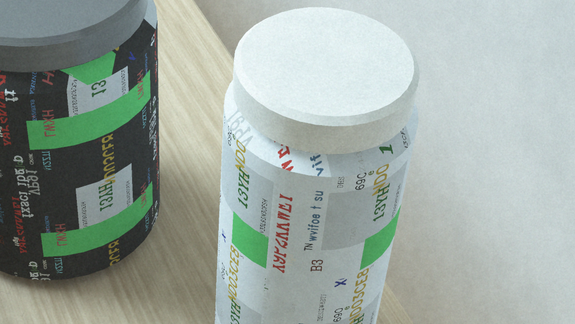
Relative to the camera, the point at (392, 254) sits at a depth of 86.8 centimetres.
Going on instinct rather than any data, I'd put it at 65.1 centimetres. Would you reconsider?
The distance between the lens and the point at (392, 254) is 86.8 centimetres.
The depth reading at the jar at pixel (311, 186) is 31.8 centimetres.
